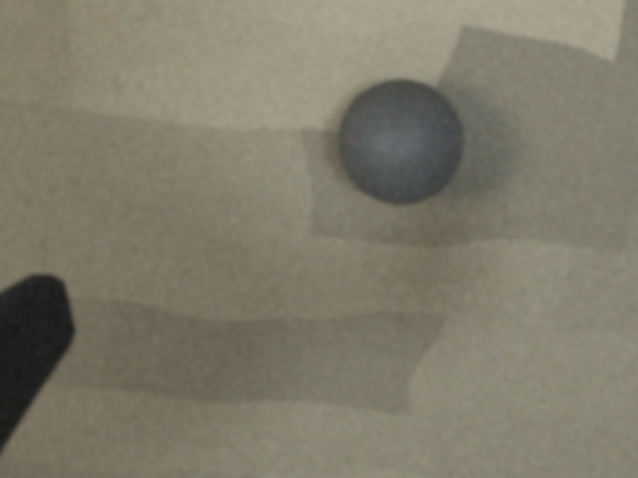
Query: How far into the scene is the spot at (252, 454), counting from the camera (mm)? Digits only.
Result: 382
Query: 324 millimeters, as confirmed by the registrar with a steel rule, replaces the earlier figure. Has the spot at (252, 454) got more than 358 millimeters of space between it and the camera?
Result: no
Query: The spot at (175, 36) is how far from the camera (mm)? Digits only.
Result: 260
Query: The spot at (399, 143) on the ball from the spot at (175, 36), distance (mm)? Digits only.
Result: 78
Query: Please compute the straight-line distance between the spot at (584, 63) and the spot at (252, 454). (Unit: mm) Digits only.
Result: 179
